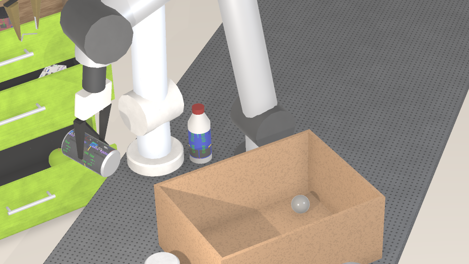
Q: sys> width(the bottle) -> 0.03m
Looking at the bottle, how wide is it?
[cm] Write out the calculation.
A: Actual size ≈ 3.0 cm (as stated)
Answer: 3.0 cm
